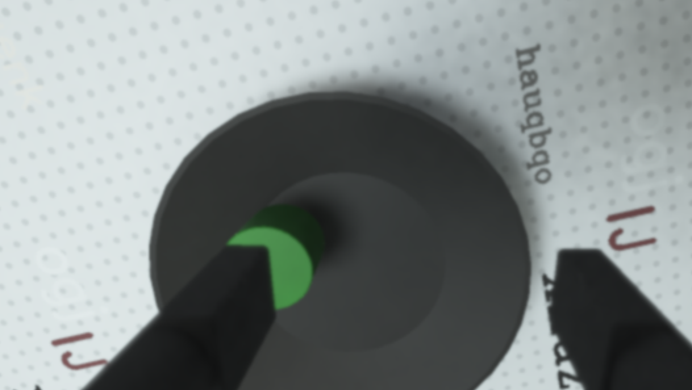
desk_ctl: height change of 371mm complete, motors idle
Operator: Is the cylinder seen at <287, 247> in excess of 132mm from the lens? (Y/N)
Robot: Y
